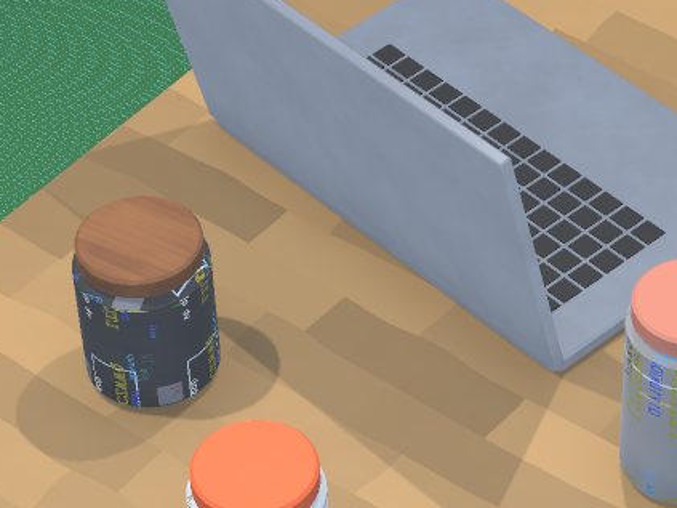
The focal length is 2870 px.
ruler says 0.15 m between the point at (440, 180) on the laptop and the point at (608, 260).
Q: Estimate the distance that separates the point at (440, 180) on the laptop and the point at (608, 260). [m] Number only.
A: 0.15
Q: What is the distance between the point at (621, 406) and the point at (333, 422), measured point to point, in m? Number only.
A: 0.15
